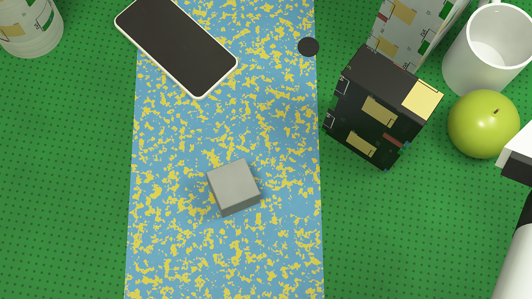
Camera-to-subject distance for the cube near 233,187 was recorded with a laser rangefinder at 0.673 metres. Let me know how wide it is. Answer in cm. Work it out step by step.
Distance ≈ 67.3 cm (given)
Edge pixels: (213, 195), (253, 178)
Apparent size = √((253 - 213)² + (195 - 178)²) = 43 px
Focal length ≈ 650 px
Real size = distance × apparent size / focal length = 67.3 × 43 / 650 = 4.5 cm
